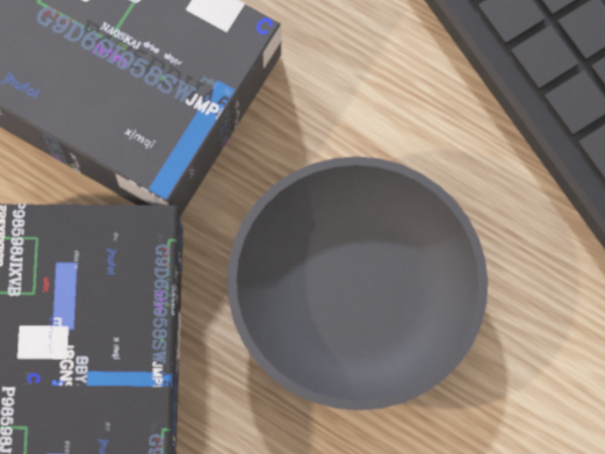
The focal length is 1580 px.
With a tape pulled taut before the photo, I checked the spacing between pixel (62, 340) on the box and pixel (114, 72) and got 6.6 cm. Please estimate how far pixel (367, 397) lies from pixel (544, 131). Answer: 7.9 cm
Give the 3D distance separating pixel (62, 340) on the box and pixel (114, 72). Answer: 6.6 cm
